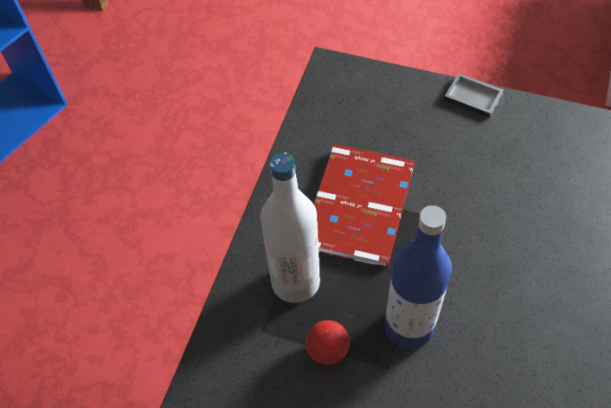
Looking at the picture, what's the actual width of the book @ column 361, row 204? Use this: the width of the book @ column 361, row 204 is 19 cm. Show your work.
Actual span = 19.0 cm (from the question)
So the width is 19.0 cm.
